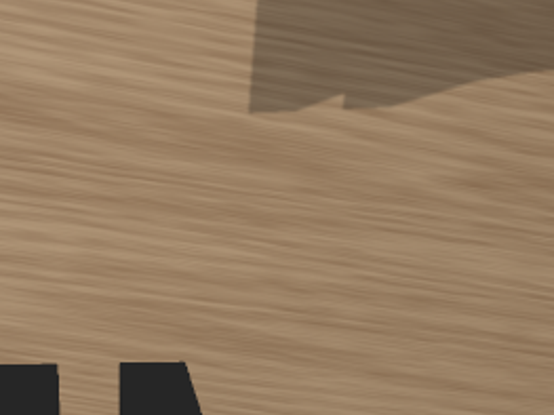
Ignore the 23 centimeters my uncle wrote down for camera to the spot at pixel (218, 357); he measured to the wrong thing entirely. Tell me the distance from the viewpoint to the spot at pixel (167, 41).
16.1 centimeters

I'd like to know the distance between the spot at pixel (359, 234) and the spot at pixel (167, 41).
5.5 centimeters

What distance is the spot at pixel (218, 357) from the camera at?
20.2 centimeters

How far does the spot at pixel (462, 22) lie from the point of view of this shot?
17.1 centimeters

